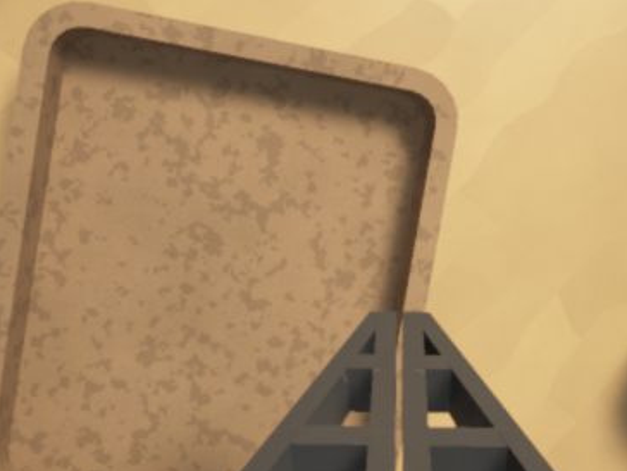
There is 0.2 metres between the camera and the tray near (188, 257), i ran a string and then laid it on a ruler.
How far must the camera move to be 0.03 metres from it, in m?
0.17
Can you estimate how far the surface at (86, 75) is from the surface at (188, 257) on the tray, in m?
0.06
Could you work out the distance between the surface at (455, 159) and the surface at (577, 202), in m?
0.04
